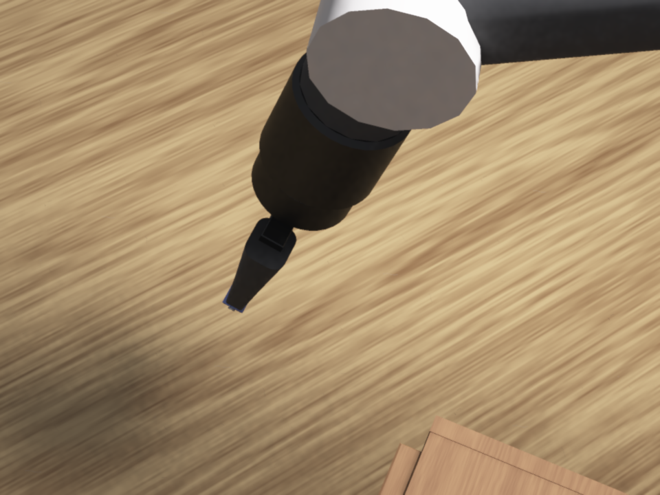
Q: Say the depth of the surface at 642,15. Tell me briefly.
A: About 68.9 cm from the camera.
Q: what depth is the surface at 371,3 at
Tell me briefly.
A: 70 cm.
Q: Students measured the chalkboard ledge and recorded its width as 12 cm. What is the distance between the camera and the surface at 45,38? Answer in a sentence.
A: It's roughly 125.9 cm from the lens.
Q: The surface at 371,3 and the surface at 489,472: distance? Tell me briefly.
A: About 23.5 cm apart.
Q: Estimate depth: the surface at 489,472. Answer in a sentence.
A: It's roughly 75.7 cm from the lens.
